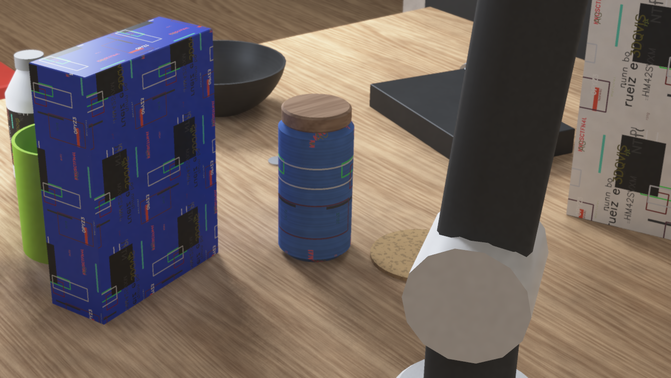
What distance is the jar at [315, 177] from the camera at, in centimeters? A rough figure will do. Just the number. 103
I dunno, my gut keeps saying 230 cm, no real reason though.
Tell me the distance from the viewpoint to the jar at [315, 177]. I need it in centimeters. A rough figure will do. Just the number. 103
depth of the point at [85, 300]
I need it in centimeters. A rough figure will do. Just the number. 97
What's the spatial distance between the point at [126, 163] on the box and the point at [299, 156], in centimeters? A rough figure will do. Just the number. 16
